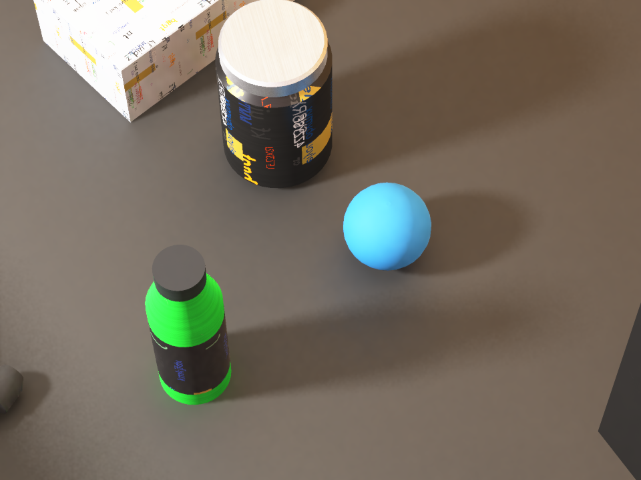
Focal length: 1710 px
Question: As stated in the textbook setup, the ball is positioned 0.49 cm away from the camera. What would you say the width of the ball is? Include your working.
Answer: 0.49 cm can't be right, so I'll go by the picture.
Depth ≈ 108.6 cm
Endpoints: (343, 226), (431, 226)
Apparent size = 431 − 343 = 88 px
Real size = depth × apparent size / focal length = 108.6 × 88 / 1710 = 5.6 cm
